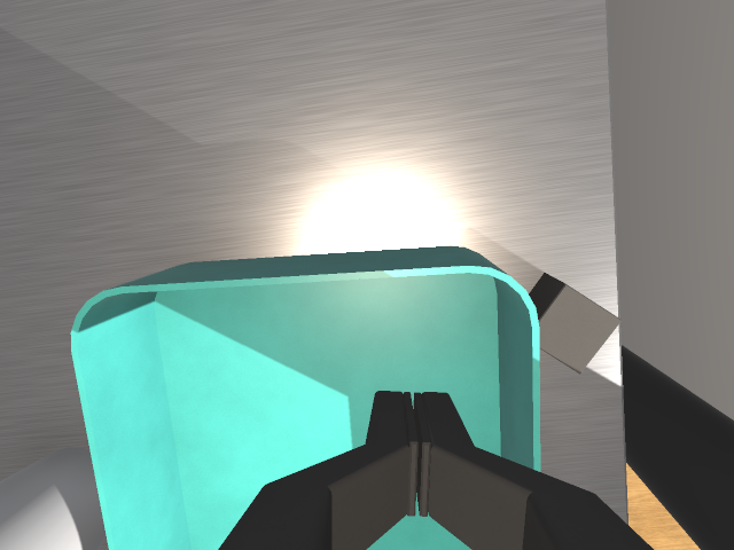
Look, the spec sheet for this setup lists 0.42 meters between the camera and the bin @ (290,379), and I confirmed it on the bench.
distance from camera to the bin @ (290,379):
0.42 meters.
